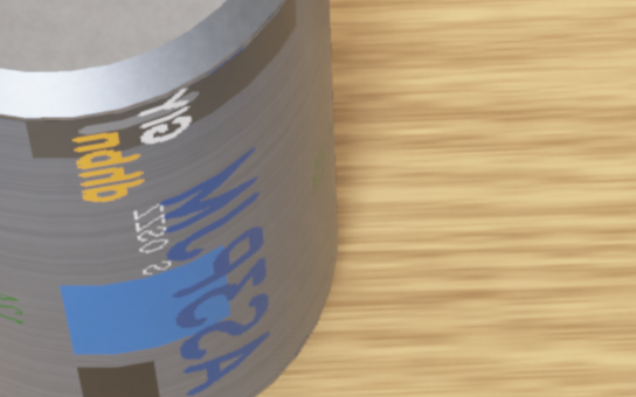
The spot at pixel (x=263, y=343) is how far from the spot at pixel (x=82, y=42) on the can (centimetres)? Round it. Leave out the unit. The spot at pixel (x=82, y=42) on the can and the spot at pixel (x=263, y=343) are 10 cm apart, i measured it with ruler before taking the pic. 10
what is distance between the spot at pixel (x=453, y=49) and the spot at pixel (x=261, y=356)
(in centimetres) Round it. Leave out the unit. 7
